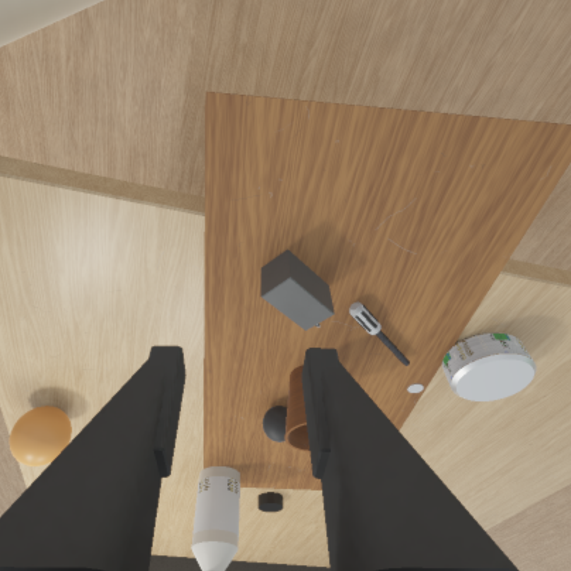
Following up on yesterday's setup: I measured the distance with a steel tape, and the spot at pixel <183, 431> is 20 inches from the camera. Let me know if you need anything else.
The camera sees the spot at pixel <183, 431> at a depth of 20 inches.
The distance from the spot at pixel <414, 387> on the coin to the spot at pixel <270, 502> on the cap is 13 inches.
